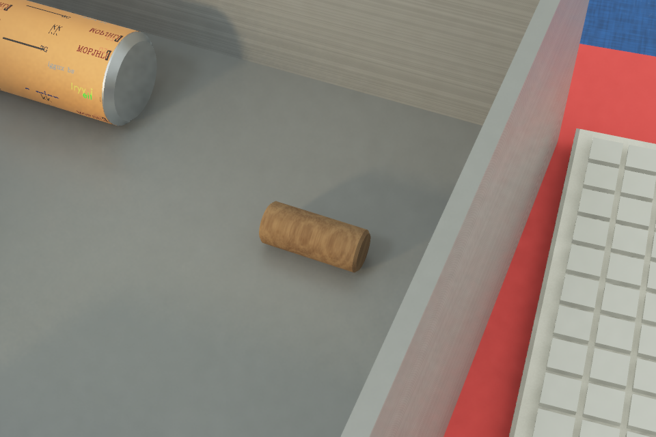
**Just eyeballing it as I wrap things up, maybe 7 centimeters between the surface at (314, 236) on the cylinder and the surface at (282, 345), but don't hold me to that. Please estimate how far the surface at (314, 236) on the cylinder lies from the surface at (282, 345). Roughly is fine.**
6 centimeters

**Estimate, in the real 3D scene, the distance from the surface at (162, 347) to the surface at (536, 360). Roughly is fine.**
Around 17 centimeters, point to point.

